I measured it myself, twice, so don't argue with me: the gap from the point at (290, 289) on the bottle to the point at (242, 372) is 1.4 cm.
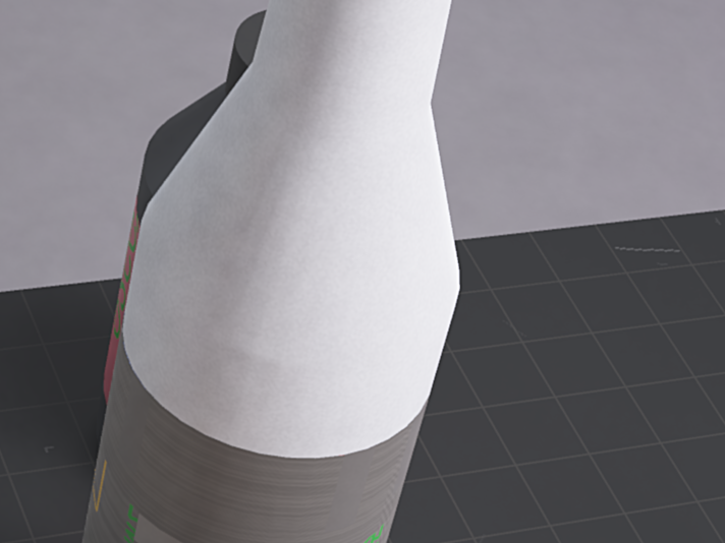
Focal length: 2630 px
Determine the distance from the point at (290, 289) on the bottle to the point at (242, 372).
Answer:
1.4 cm
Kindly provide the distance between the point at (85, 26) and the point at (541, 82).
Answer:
26.9 cm
